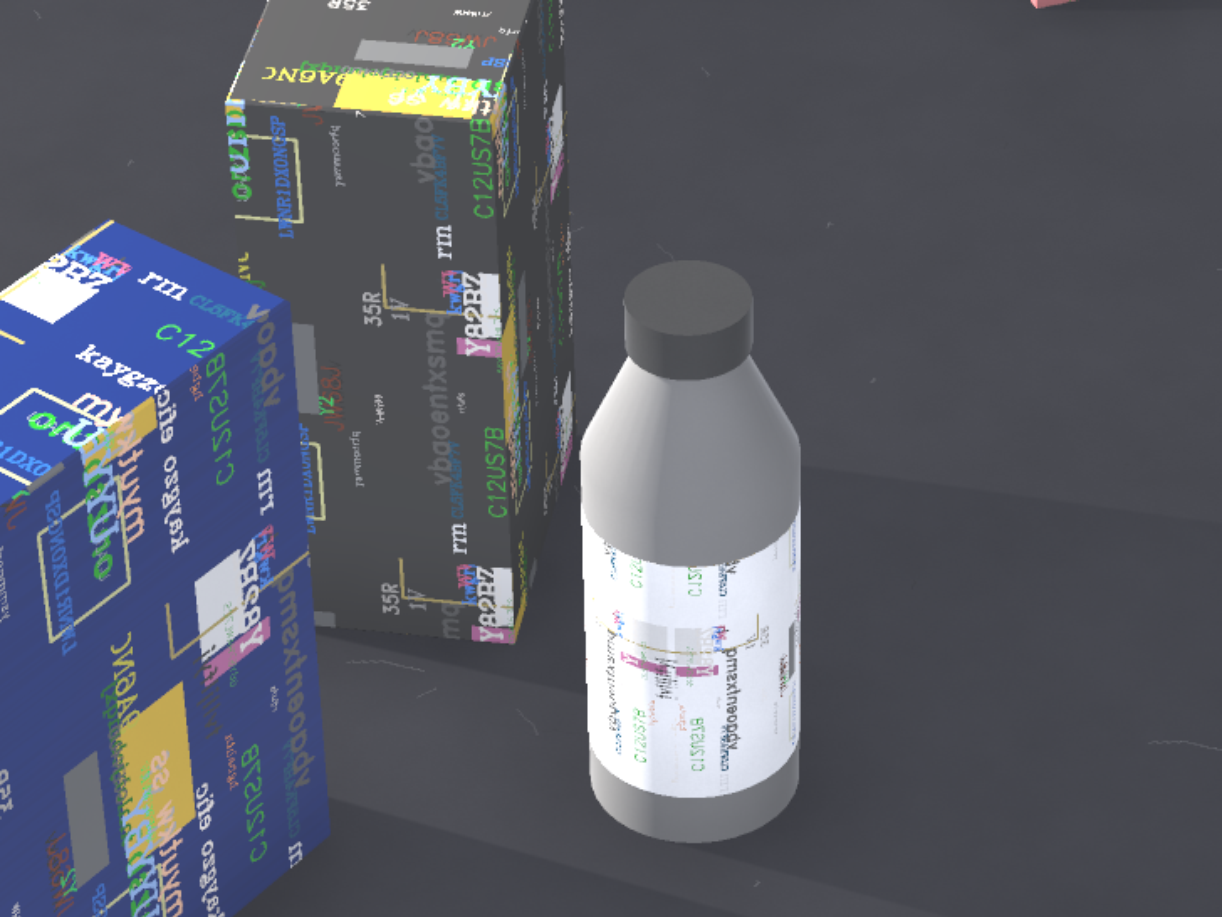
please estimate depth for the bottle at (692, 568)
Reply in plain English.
Its depth is about 117.1 cm.
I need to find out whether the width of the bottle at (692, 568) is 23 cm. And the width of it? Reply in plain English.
Around 5.2 cm, I'd say.
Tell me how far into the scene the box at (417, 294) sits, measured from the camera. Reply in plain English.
Around 121.8 cm.
